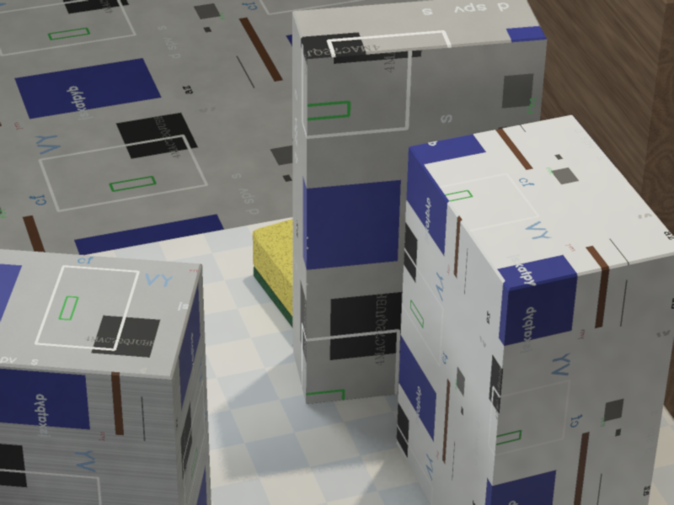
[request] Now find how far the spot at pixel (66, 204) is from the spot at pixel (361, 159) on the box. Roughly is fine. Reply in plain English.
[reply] Measured point to point, the spot at pixel (361, 159) on the box and the spot at pixel (66, 204) are 1.63 meters apart.
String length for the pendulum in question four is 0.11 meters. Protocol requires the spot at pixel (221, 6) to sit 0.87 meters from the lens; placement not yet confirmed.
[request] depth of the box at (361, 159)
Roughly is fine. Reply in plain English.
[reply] The distance from the camera to the box at (361, 159) is 0.78 meters.
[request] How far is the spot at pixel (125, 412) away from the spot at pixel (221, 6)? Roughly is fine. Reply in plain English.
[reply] The straight-line distance between the spot at pixel (125, 412) and the spot at pixel (221, 6) is 2.18 meters.
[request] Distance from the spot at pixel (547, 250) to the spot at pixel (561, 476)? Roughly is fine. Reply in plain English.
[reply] The straight-line distance between the spot at pixel (561, 476) and the spot at pixel (547, 250) is 0.1 meters.
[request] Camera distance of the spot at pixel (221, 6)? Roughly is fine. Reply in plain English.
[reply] The distance from the camera to the spot at pixel (221, 6) is 2.78 meters.
